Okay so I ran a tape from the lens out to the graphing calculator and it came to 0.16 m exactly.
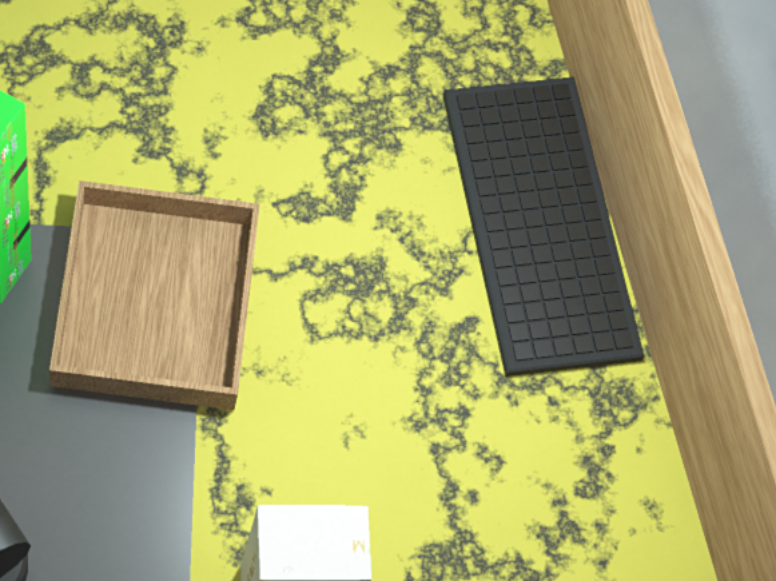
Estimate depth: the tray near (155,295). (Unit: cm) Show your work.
Actual size ≈ 17.2 cm
Edges: (63, 283), (247, 307)
Apparent size = √((247 − 63)² + (307 − 283)²) = 186 px
Focal length ≈ 1890 px
Depth = focal length × actual size ÷ apparent size = 1890 × 17.2 ÷ 186 = 174.8 cm
